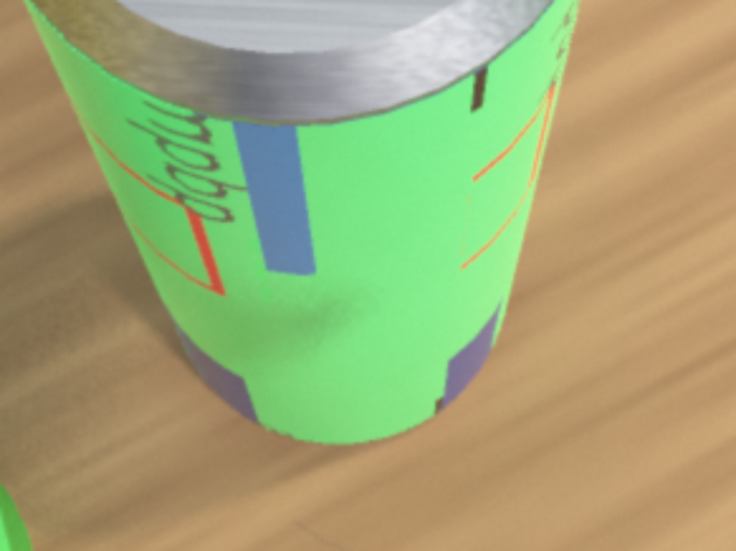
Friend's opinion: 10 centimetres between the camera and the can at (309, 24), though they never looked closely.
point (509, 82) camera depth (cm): 14
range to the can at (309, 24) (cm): 13
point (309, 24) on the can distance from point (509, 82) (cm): 2
